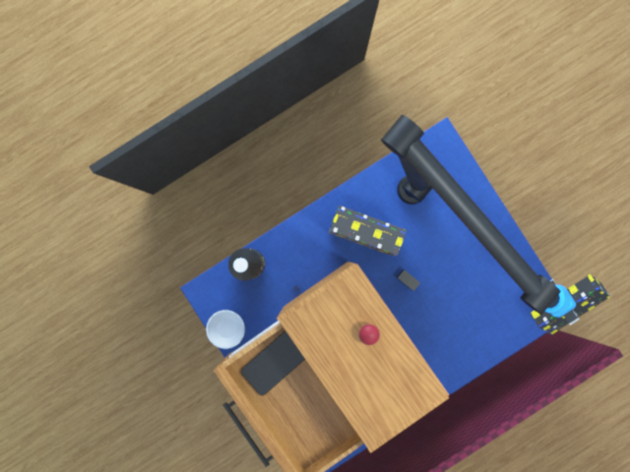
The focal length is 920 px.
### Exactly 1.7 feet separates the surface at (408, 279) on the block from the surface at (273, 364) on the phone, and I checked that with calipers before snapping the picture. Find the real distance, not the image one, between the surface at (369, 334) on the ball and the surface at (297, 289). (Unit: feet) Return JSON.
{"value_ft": 1.9}

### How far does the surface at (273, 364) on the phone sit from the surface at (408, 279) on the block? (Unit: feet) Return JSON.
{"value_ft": 1.7}

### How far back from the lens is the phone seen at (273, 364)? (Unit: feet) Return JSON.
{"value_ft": 7.6}

